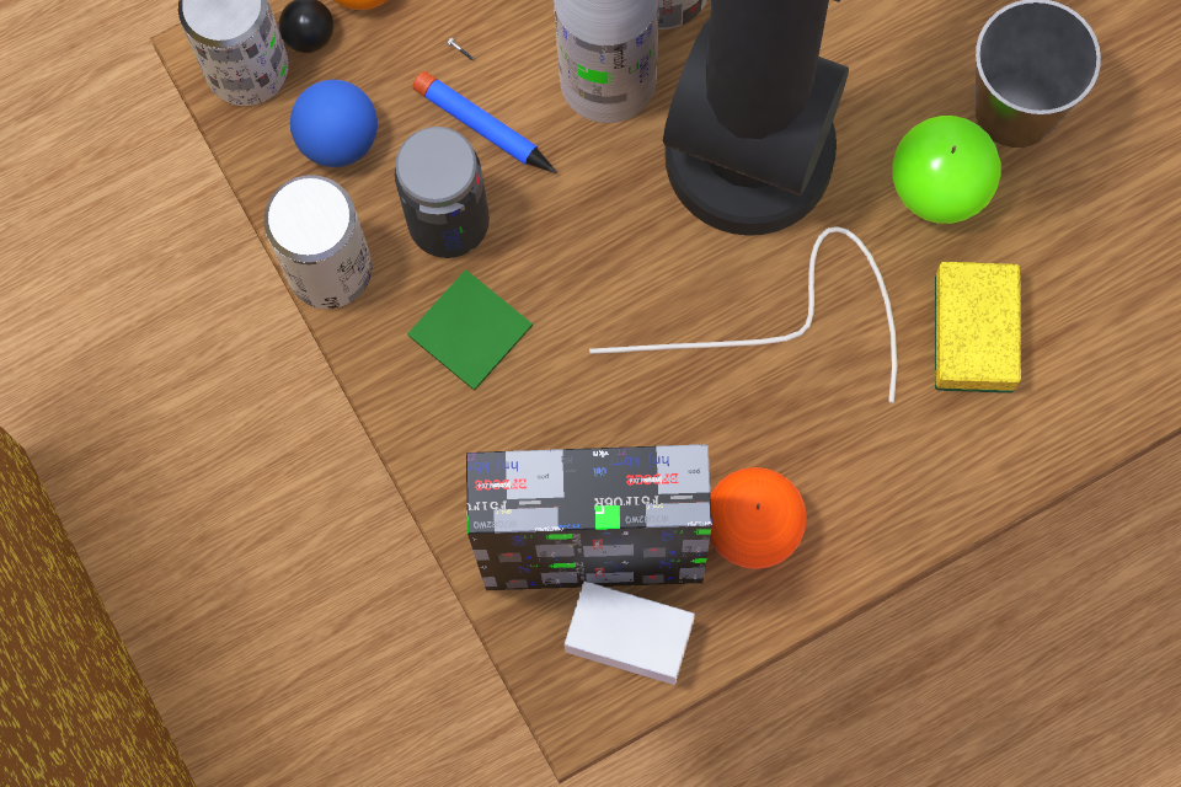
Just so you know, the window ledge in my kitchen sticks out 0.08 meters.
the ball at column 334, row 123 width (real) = 0.06 meters
